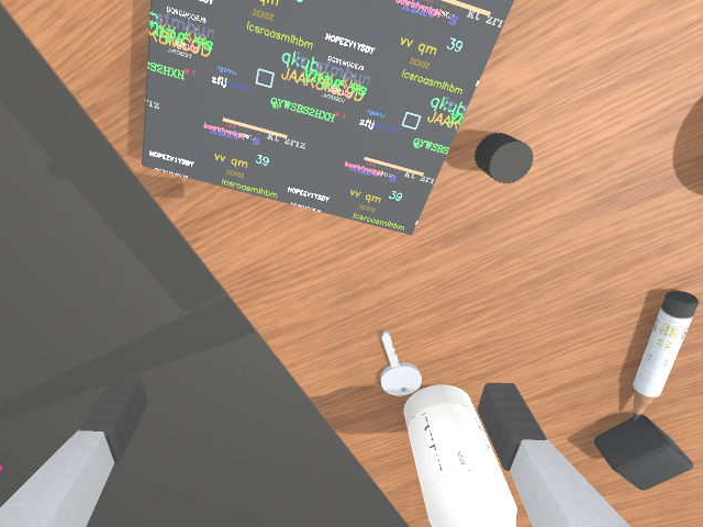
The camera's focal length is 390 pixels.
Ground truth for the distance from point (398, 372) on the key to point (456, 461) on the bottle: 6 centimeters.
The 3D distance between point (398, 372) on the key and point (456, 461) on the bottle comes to 6 centimeters.
